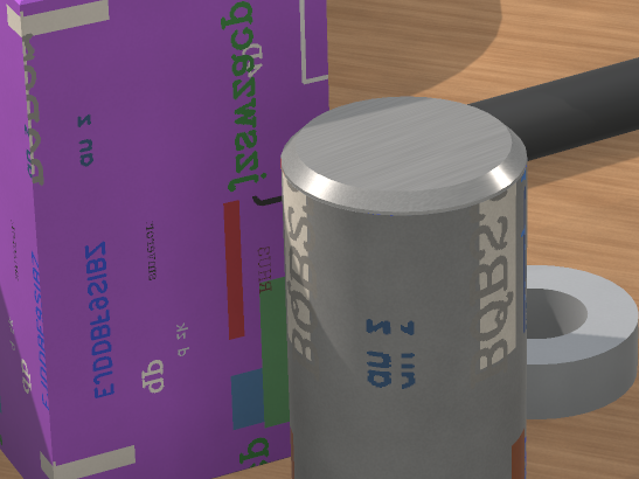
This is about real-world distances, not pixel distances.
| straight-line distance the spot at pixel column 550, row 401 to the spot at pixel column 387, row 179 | 5.9 in |
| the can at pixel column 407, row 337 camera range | 33.8 in |
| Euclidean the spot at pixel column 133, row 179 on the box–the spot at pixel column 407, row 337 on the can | 3.7 in |
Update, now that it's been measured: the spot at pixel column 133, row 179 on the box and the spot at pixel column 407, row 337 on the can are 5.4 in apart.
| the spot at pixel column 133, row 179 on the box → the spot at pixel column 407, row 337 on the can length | 5.4 in |
